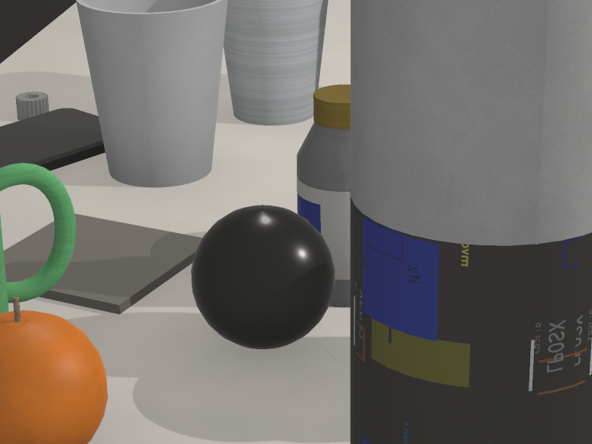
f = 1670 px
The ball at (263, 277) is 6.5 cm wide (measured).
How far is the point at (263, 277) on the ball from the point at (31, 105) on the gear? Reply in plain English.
Straight line: 39.8 cm.
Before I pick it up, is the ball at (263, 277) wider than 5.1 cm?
Yes.
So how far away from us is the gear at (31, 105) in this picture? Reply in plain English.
109.4 cm from the camera.
